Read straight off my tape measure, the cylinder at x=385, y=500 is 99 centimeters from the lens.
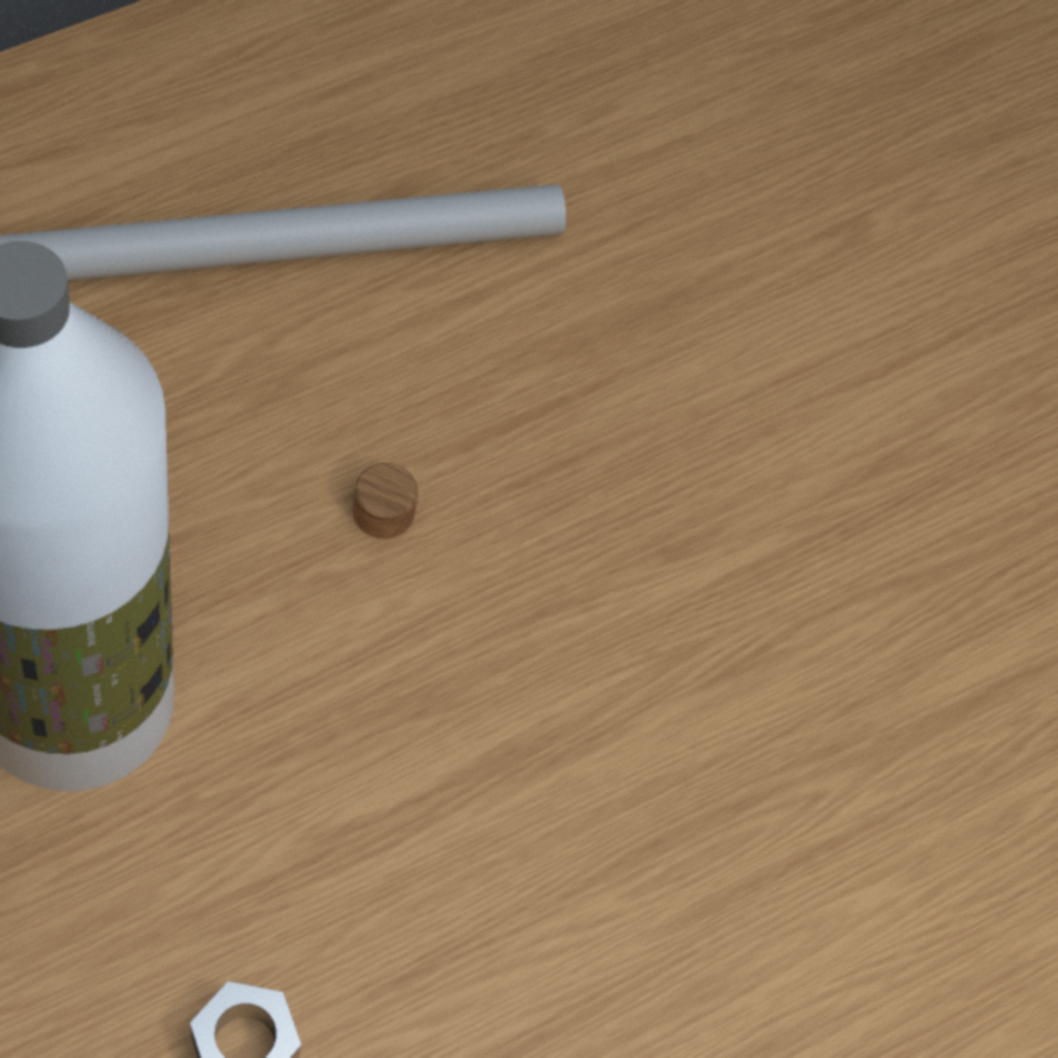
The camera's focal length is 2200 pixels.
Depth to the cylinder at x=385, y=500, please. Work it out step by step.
Depth = 99.0 cm, as given
There's nothing to calculate: the depth is 99.0 cm.
